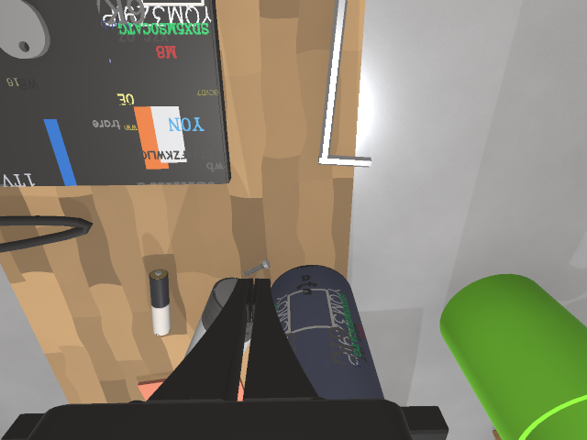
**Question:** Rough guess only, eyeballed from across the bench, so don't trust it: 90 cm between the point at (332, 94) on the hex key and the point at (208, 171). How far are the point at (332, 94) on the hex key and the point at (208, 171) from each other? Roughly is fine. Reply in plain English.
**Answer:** ~7 cm

